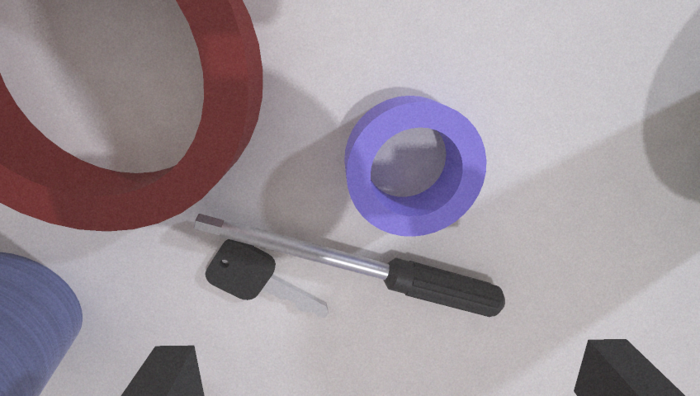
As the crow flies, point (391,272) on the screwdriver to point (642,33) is 126 mm.
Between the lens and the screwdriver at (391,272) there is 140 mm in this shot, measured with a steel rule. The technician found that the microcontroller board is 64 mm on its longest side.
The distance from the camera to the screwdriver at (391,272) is 140 mm.
